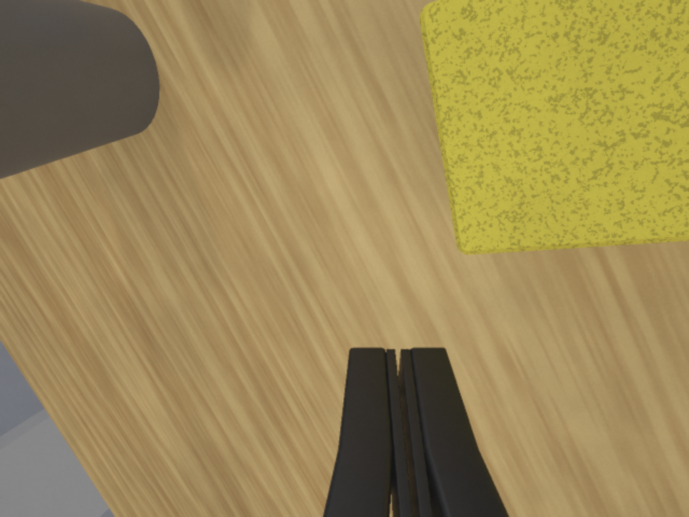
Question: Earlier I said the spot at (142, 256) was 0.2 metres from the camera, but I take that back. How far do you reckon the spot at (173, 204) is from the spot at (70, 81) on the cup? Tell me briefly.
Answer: roughly 0.078 metres

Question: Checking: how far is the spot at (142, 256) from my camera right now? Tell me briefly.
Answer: Depth: 0.267 metres.

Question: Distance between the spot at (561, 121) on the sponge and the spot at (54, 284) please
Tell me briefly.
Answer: Roughly 0.33 metres in a straight line.

